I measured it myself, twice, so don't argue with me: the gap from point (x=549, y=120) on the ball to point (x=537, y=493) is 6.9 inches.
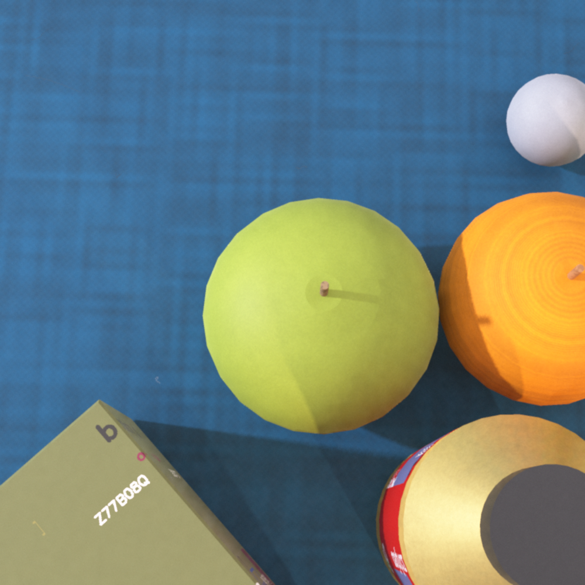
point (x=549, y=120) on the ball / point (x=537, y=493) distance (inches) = 6.9
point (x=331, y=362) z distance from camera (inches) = 12.5
